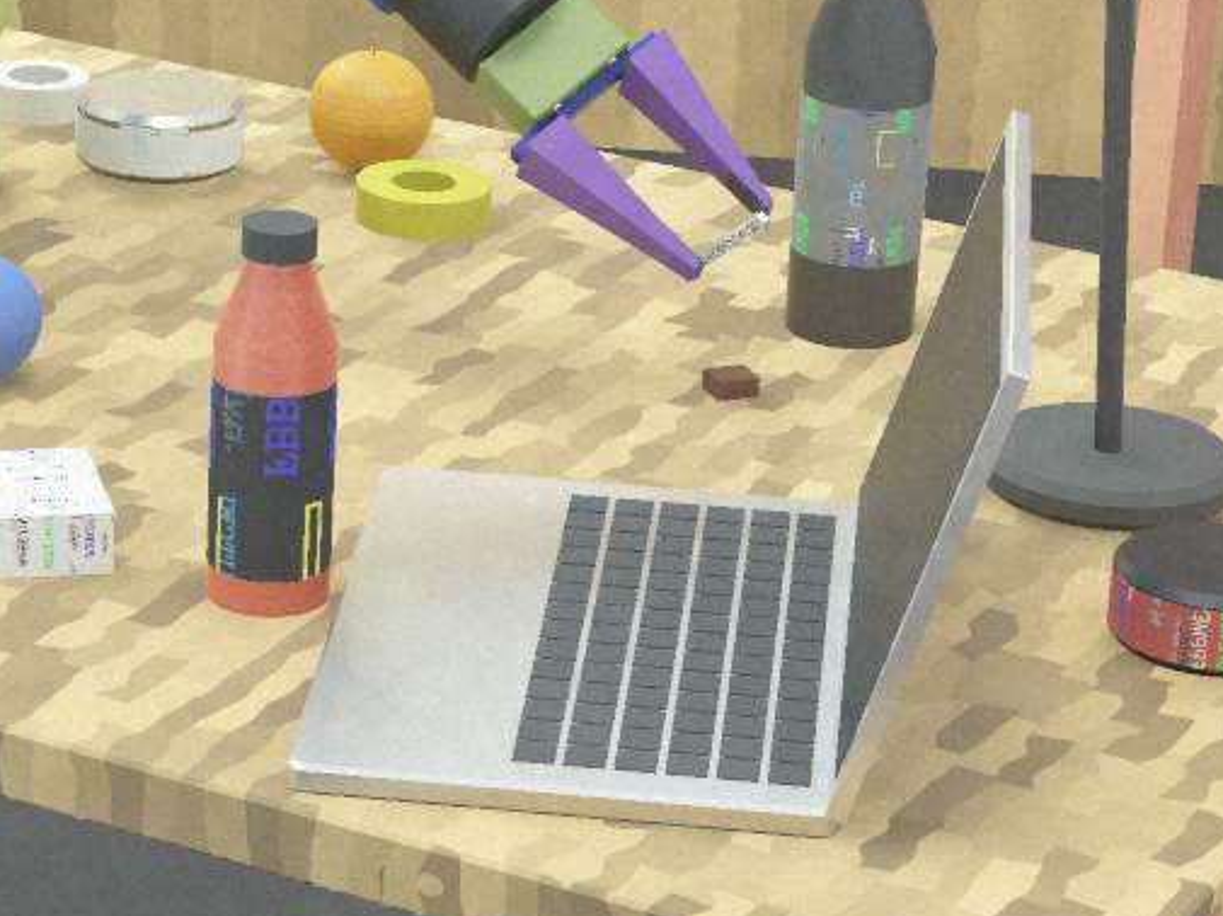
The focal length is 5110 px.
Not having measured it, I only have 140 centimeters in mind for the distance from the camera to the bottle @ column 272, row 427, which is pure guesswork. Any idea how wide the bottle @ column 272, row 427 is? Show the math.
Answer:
Distance from the camera ≈ 202.0 cm
Endpoints: (213, 411), (336, 415)
Span in pixels = √((336 - 213)² + (415 - 411)²) = 123 px
True span = distance from the camera · span in pixels / focal length = 202.0 · 123 / 5110 = 4.9 cm
